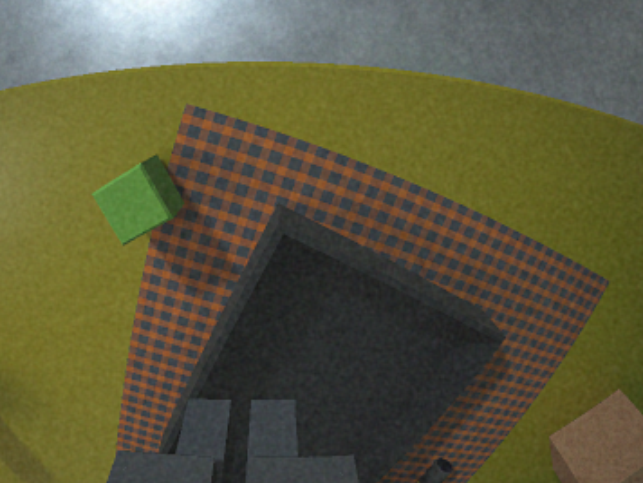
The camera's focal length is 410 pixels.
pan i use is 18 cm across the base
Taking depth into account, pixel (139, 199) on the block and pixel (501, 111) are 15.9 cm apart.
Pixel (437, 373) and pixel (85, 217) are 19.6 cm apart.
